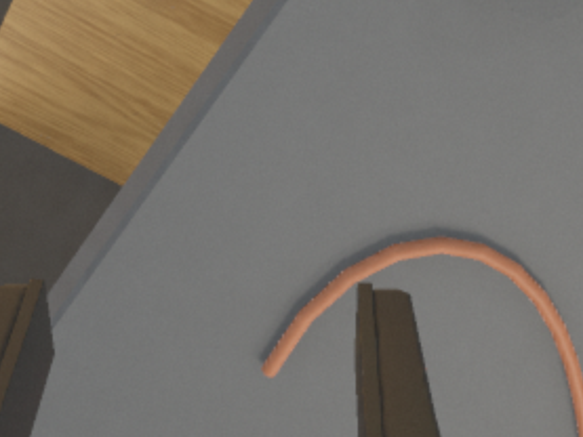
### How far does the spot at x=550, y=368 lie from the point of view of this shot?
40.3 cm

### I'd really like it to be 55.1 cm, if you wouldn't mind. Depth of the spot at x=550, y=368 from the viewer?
40.3 cm

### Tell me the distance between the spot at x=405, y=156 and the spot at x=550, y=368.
10.4 cm

